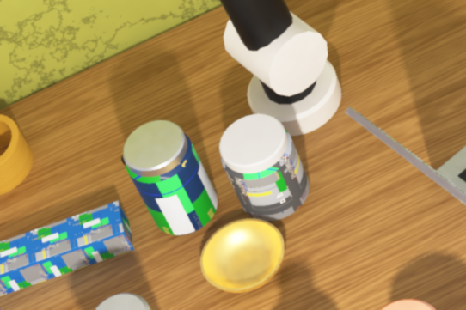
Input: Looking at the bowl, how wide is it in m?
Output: 0.1 m.
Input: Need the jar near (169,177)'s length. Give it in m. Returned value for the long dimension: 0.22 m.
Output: 0.22 m.
